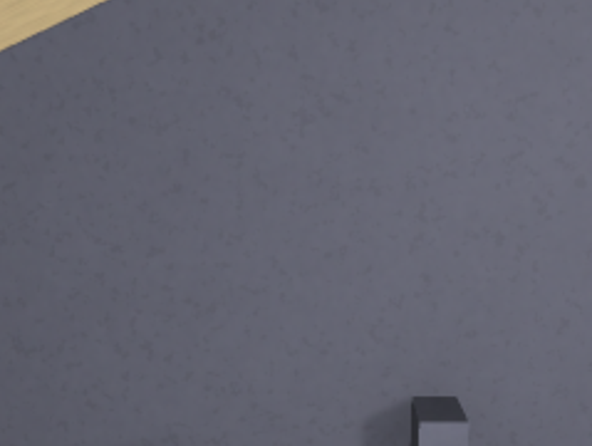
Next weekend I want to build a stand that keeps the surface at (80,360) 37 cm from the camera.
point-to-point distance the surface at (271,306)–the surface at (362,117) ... 9.8 cm.
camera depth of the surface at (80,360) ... 29.2 cm.
